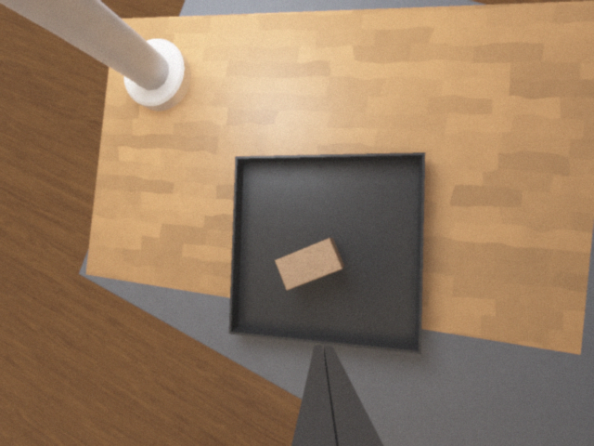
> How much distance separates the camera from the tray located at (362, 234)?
around 36.9 centimeters
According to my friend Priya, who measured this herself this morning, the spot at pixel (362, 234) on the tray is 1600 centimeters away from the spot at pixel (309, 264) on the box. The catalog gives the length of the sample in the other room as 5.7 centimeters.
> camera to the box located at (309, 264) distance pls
around 34.2 centimeters
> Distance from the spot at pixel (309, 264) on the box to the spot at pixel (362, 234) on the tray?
It looks closer to 7.5 centimeters, so I'd double-check that 1600 centimeters.
